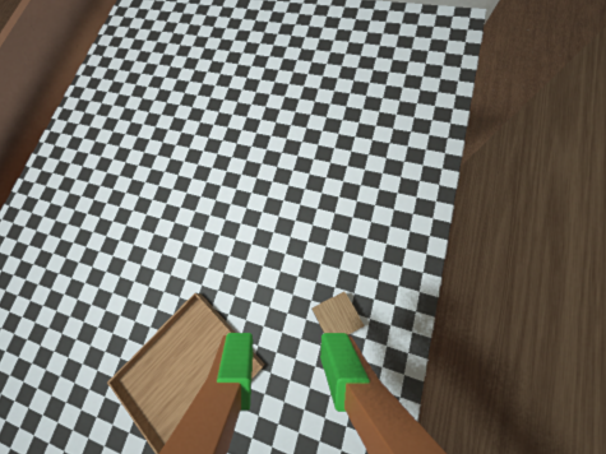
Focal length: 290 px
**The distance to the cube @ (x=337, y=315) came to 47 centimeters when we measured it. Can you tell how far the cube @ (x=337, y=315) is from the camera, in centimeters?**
47 centimeters

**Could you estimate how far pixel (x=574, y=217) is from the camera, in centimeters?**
roughly 66.1 centimeters

